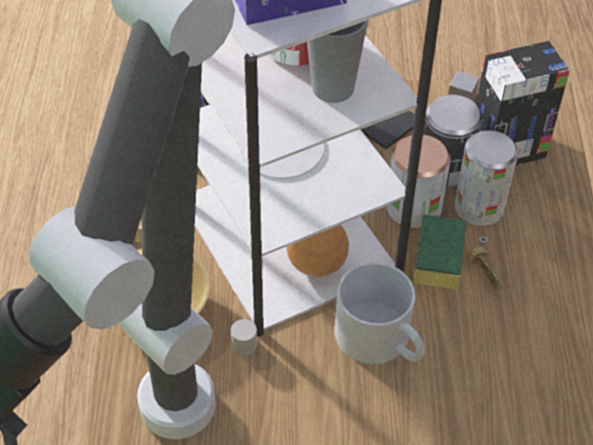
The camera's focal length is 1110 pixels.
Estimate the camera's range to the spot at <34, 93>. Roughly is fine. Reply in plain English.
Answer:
It's roughly 105 inches from the lens.
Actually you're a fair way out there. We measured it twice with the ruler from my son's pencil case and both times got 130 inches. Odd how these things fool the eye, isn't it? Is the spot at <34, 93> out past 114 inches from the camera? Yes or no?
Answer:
yes
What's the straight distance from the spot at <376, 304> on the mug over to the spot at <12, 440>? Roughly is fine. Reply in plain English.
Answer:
Straight line: 29 inches.
